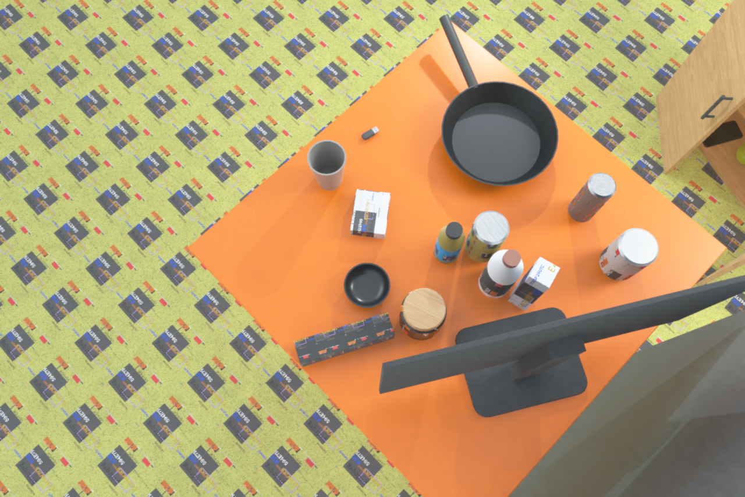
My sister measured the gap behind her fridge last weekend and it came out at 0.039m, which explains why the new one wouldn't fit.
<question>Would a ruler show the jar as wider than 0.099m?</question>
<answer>No.</answer>
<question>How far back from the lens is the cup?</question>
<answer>1.315m.</answer>
